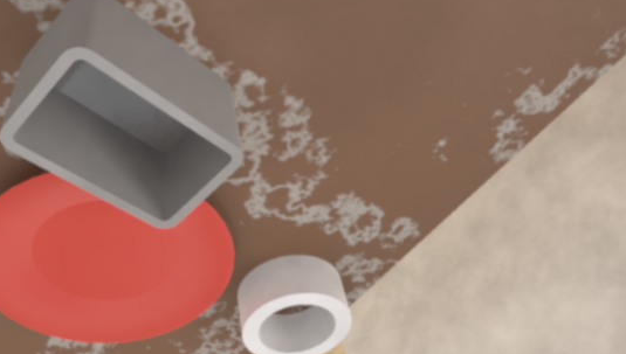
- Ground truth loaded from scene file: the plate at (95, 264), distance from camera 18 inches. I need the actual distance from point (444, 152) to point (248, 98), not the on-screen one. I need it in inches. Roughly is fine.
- Approximately 6 inches.
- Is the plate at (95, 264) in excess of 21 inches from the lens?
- No.
